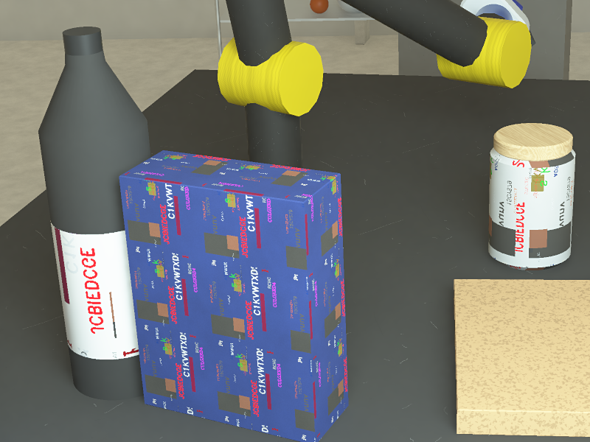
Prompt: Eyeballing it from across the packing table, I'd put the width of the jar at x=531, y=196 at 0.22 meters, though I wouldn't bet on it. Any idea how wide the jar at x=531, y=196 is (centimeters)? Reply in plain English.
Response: I'd put it at 8.3 centimeters.

